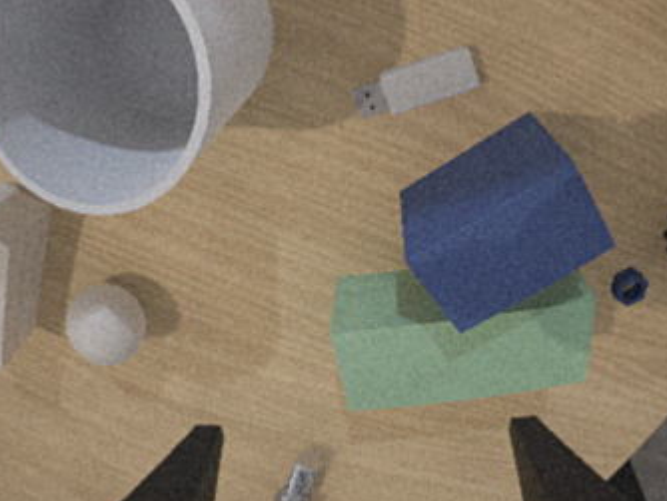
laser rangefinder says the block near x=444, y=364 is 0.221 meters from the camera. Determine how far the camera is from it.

You said it's 0.221 meters.

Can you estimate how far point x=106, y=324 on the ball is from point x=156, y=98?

Straight line: 0.103 meters.

